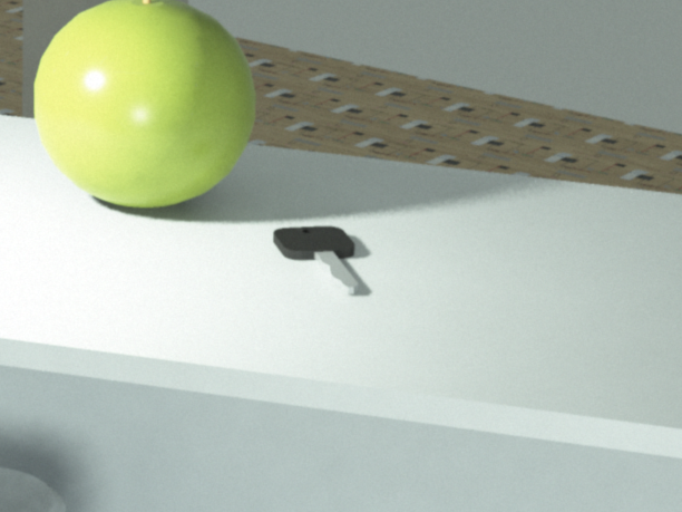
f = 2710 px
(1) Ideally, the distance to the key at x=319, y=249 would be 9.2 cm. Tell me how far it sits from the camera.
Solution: 87.6 cm.
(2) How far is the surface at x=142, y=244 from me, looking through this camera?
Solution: 88.2 cm.
